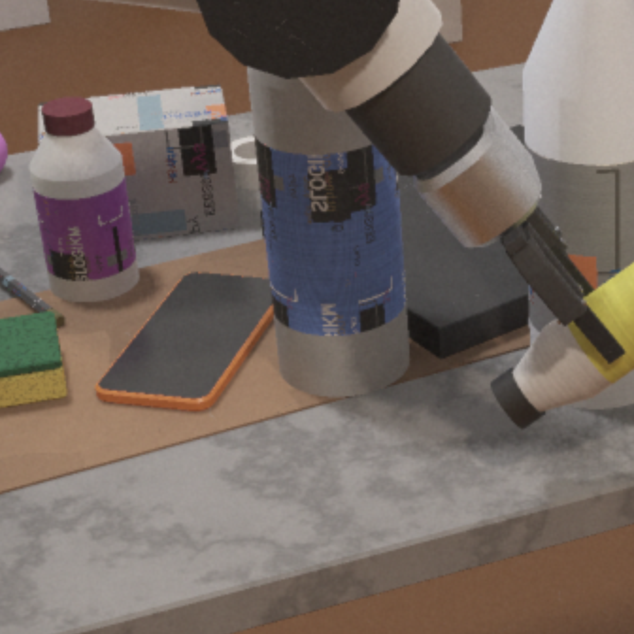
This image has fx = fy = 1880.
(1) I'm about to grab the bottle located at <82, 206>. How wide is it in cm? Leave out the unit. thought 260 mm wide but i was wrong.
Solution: 5.3
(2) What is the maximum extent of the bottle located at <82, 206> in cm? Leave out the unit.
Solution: 12.5
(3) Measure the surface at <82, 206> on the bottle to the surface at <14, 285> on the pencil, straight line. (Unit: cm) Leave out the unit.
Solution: 7.9
